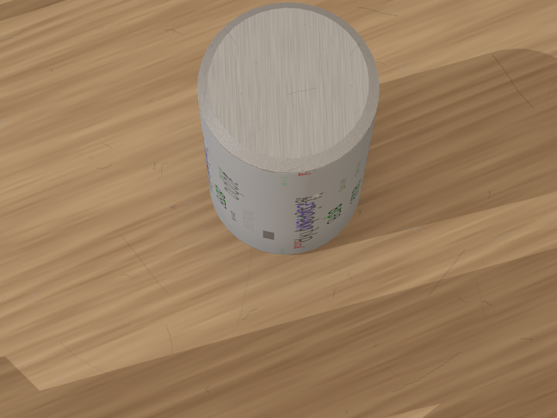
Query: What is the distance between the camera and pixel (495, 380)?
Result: 63.3 centimeters
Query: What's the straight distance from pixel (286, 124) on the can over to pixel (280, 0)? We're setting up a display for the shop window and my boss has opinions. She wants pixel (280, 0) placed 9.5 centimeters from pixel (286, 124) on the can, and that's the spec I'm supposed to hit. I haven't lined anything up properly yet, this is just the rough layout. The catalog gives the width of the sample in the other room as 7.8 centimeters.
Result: 16 centimeters
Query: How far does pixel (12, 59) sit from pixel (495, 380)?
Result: 25.5 centimeters
